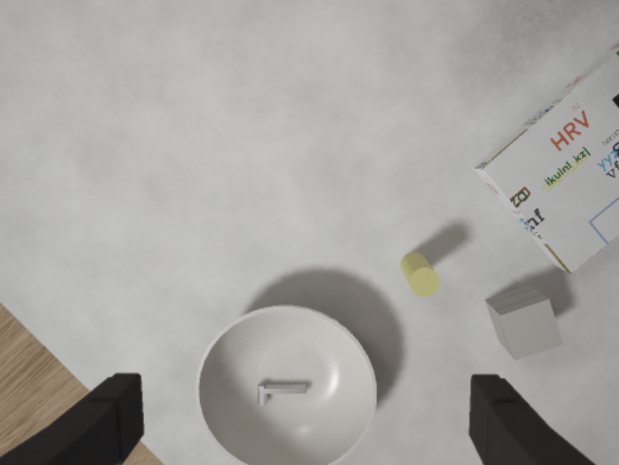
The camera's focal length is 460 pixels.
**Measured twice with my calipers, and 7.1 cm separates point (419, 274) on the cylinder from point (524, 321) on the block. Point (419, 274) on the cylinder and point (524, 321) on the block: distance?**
7.1 cm

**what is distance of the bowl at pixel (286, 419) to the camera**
approximately 30.8 cm

